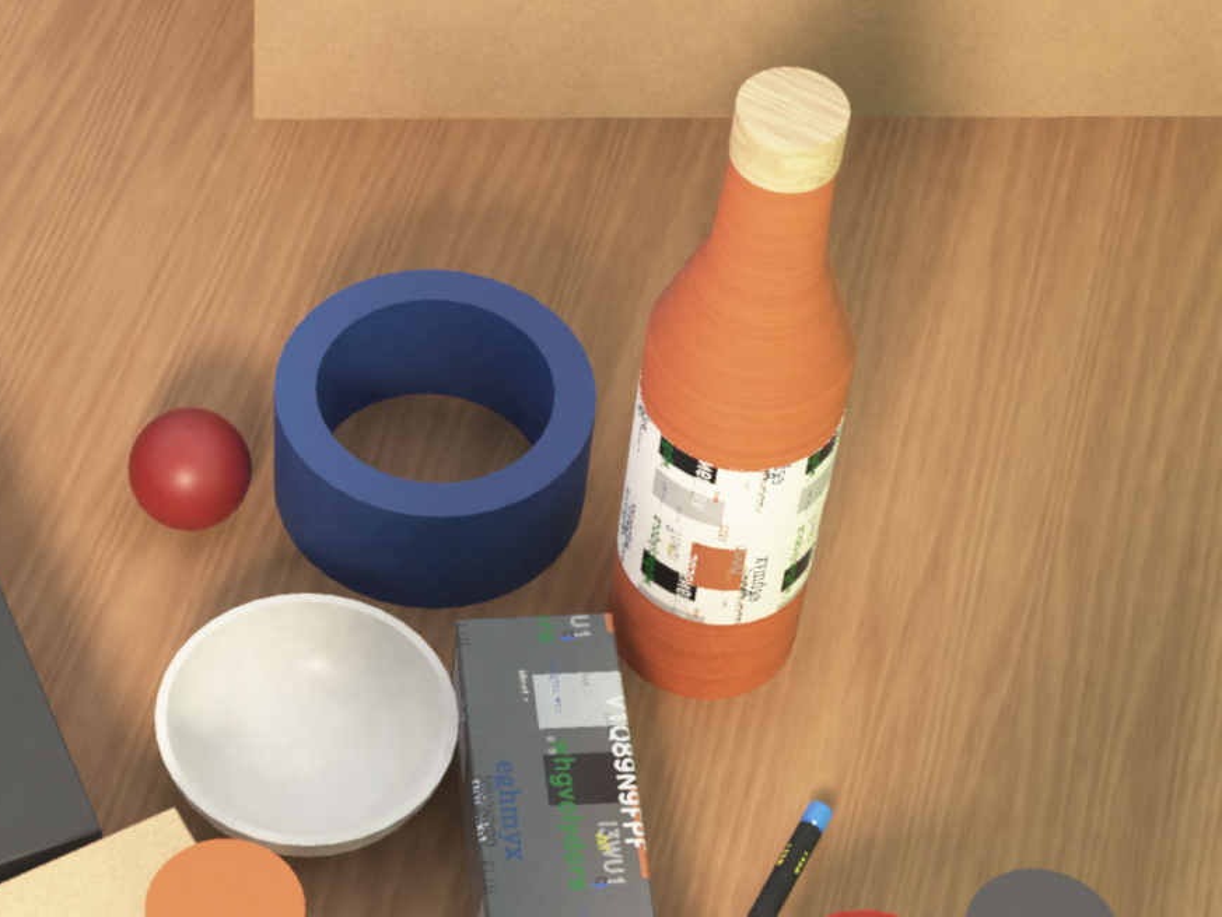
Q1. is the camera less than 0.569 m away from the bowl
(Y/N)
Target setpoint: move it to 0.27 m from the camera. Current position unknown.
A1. N

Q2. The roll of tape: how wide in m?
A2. It's about 0.1 m across.

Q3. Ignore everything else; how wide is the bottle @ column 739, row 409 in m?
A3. The bottle @ column 739, row 409: about 0.058 m.

